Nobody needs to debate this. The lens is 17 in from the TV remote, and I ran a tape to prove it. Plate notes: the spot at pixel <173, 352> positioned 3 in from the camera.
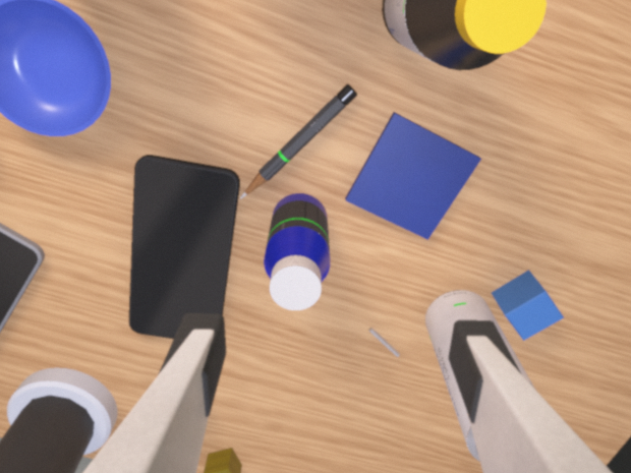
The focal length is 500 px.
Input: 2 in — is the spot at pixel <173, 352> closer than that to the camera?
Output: no
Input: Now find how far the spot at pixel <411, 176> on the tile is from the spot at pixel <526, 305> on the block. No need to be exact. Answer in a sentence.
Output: It comes to 4 in.
